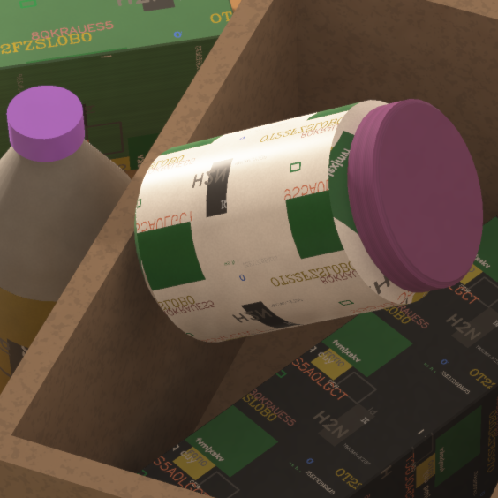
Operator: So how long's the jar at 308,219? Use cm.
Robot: ~13 cm
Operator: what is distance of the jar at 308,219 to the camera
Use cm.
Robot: ~130 cm
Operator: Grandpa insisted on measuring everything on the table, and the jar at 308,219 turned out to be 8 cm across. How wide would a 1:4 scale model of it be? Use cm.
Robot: 2 cm
